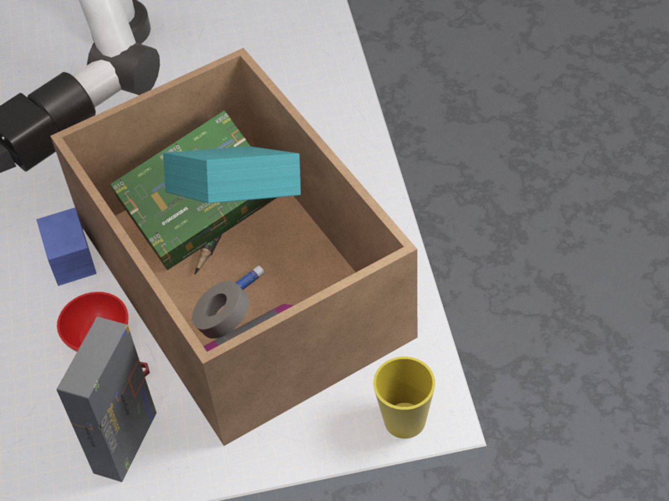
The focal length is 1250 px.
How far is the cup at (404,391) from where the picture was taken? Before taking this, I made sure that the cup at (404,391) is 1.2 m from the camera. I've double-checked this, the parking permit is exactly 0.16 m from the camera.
1.2 m
